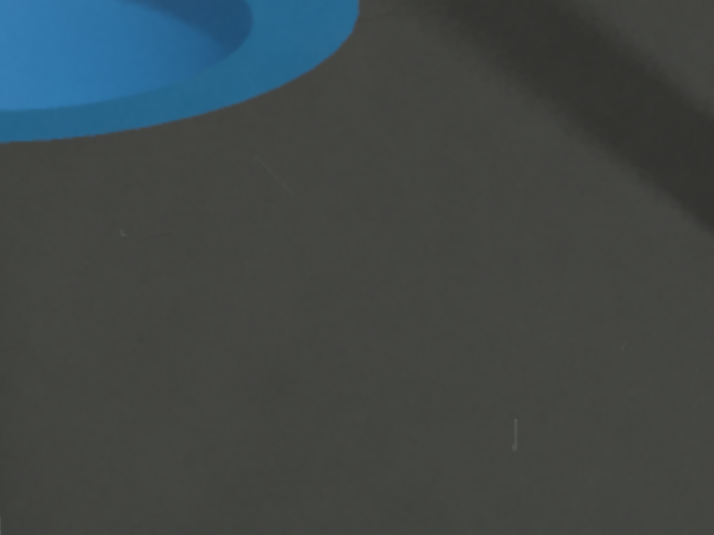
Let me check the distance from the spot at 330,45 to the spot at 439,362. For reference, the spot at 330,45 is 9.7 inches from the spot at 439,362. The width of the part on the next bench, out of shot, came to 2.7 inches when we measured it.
9.7 inches
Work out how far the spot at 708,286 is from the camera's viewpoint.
29.1 inches
